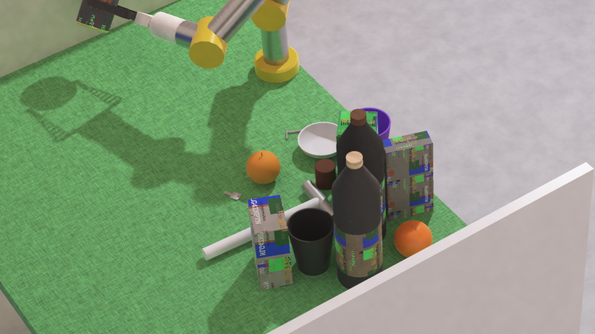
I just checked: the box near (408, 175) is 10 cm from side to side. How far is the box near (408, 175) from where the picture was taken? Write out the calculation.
True size ≈ 10.0 cm (given)
Opposite edges: (385, 177), (433, 174)
Apparent size = √((433 - 385)² + (177 - 174)²) = 48 px
Focal length ≈ 1650 px
Distance from the camera = focal length · true size / apparent size = 1650 · 10.0 / 48 = 343.8 cm
